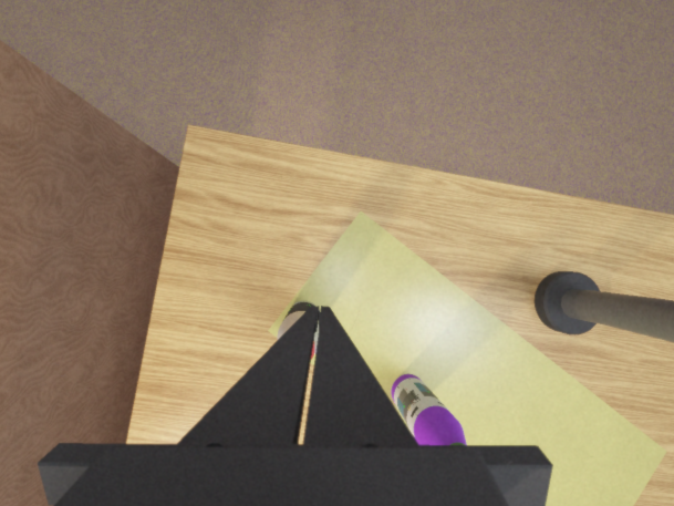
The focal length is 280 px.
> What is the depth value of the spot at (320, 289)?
about 0.396 m
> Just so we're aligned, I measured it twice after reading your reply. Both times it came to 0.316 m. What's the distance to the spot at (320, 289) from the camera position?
0.316 m
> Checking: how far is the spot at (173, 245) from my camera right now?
about 0.306 m
